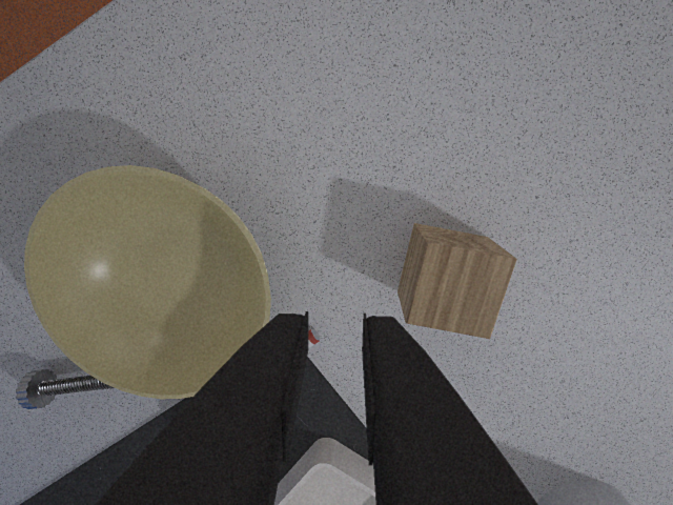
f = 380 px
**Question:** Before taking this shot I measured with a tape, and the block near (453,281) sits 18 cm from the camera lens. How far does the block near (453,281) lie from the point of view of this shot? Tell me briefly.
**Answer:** No need to estimate: it's 18 cm.

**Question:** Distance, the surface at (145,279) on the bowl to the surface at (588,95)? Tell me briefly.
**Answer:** I get 26.7 cm.

